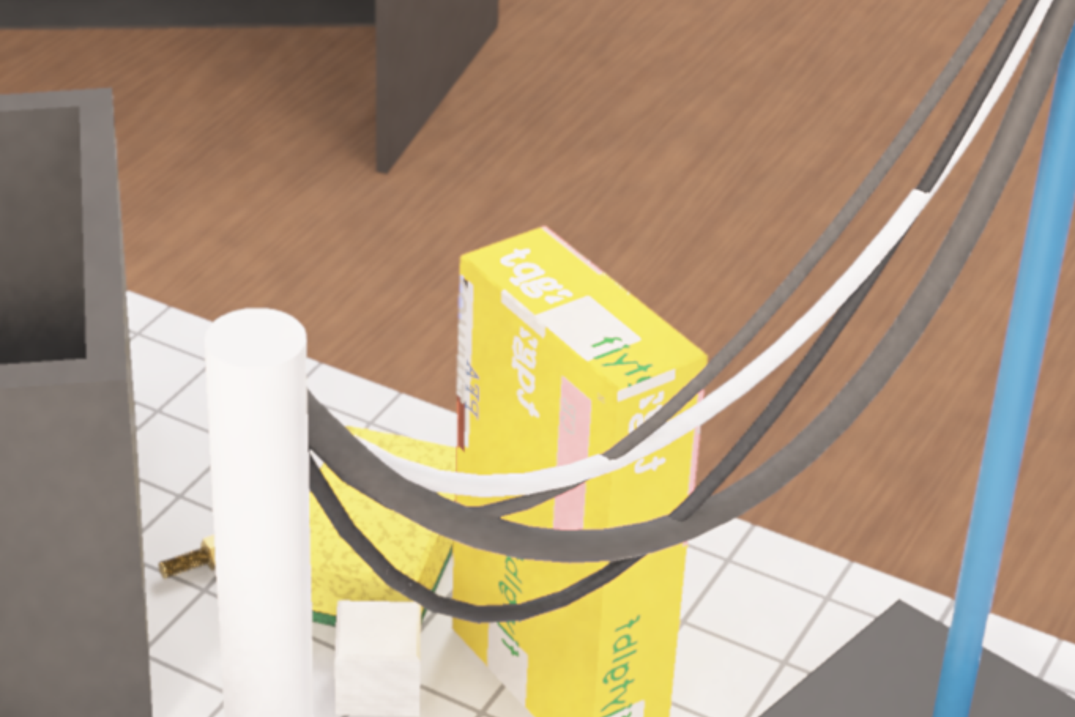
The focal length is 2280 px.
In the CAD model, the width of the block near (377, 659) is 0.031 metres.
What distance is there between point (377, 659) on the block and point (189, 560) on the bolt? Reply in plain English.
0.114 metres

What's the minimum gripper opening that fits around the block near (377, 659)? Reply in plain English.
0.031 metres wide.

